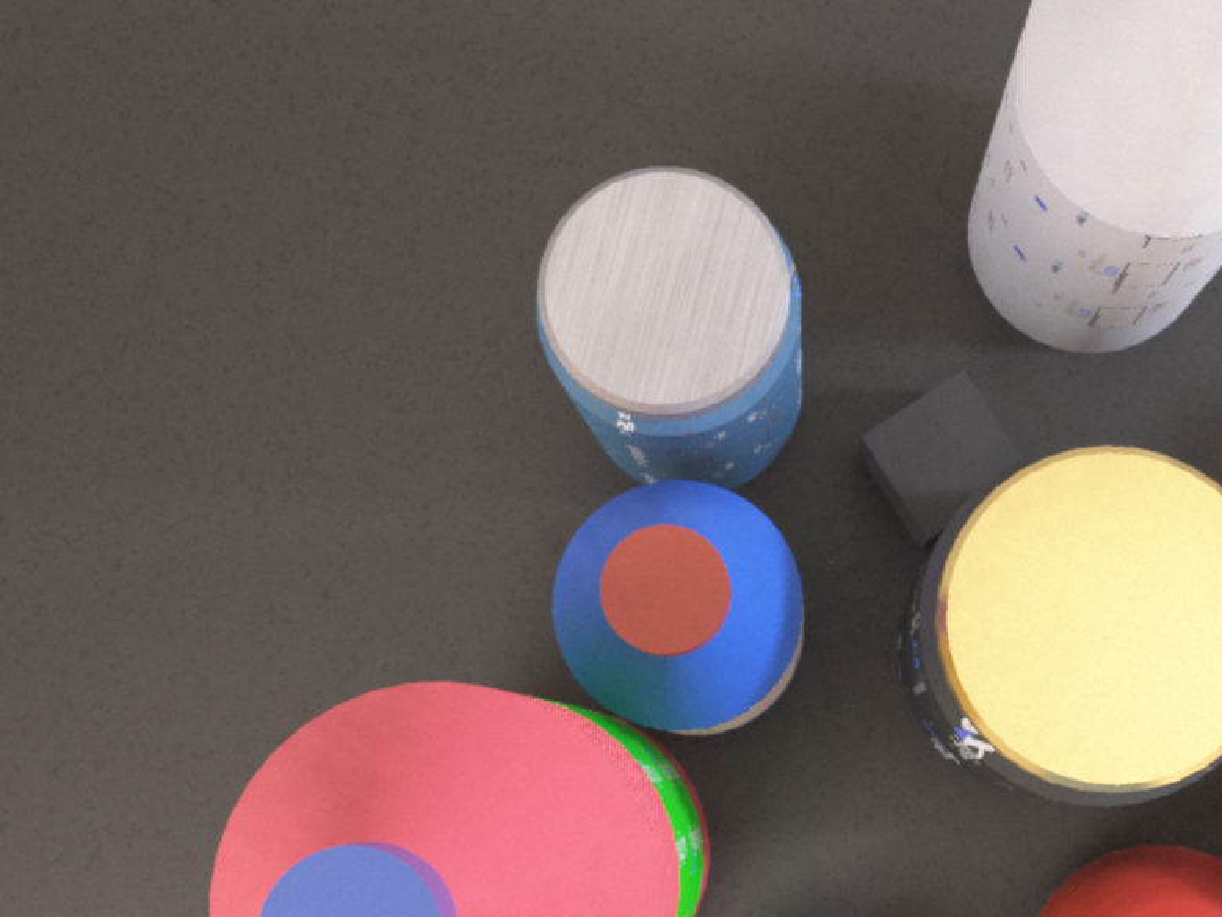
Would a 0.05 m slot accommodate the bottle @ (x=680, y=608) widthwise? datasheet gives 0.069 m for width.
Nope.
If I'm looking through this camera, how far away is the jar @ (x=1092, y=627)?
The depth is 0.562 m.
